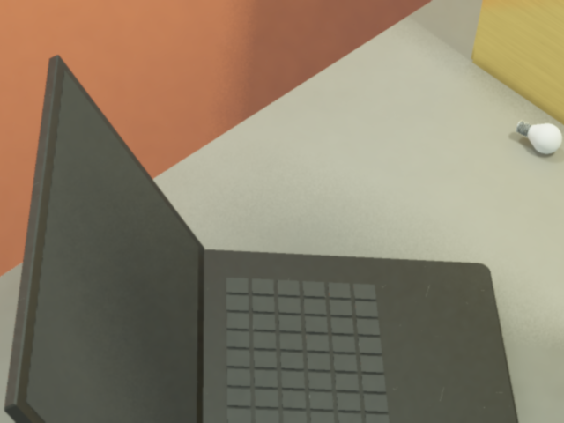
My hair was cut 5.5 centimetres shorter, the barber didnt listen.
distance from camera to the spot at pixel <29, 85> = 154.3 centimetres
